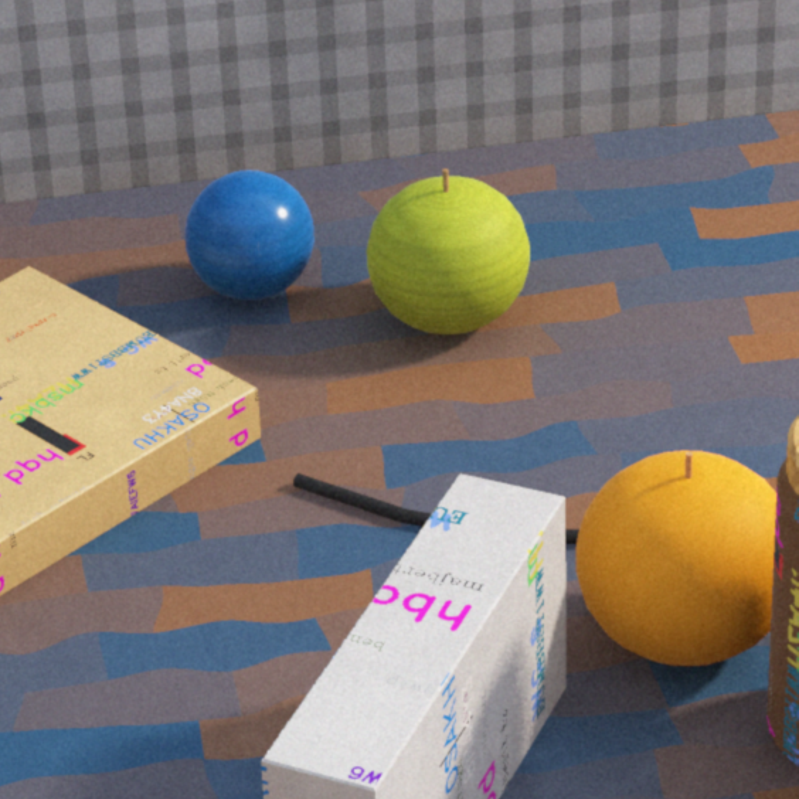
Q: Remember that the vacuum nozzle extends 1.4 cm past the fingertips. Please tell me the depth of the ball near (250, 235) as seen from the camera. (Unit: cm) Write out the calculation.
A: True size: about 5.6 cm
Edges: (184, 235), (313, 235)
Apparent size = 313 - 184 = 129 px
Focal length: about 3340 px
Distance = focal length * true size / apparent size = 3340 * 5.6 / 129 = 145.0 cm
